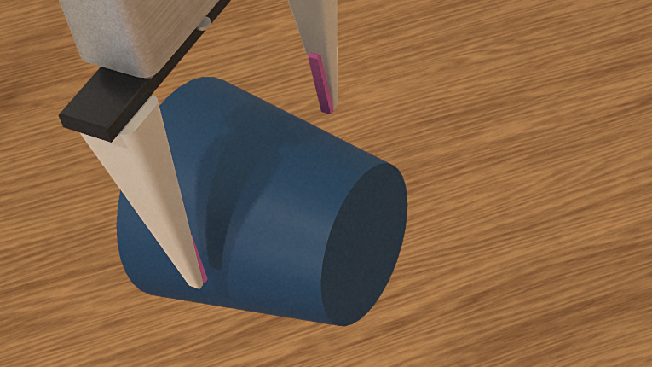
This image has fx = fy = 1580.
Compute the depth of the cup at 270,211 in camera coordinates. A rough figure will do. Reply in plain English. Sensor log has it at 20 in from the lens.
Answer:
The camera is 20 in from the cup at 270,211.
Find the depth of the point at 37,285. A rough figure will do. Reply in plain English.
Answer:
The camera is 64 in from the point at 37,285.
